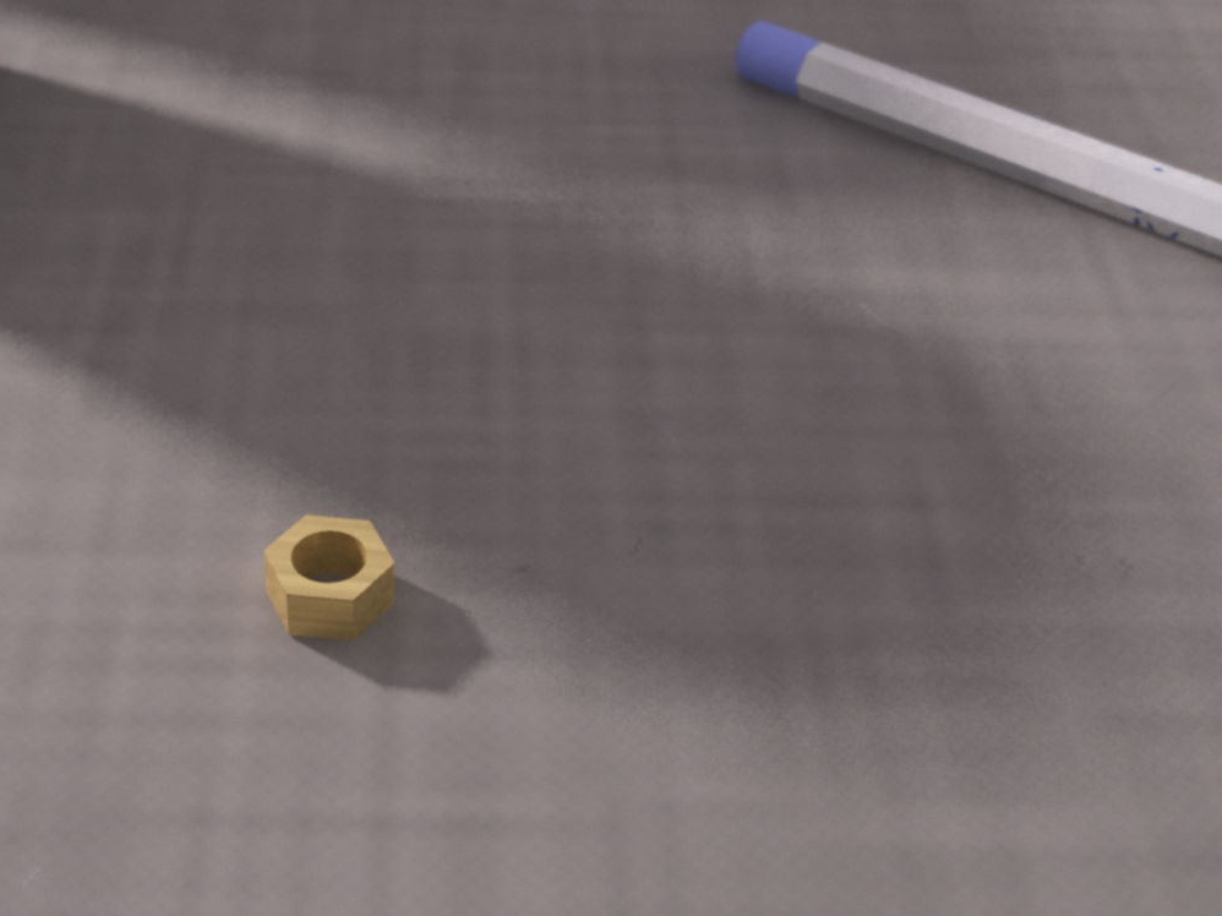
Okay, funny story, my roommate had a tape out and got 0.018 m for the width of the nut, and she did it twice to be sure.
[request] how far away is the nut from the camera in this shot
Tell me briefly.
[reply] The camera is separated from the nut by 0.279 m.
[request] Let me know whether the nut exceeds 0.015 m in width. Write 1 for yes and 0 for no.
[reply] 1
